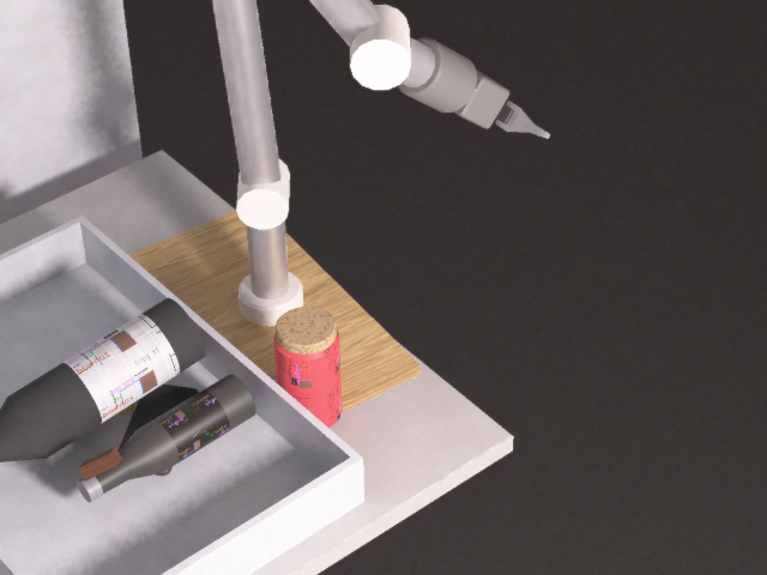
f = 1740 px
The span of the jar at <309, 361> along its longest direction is 0.13 m.
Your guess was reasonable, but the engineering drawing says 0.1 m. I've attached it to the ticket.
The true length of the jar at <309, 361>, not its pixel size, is 0.1 m.
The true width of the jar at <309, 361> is 0.06 m.
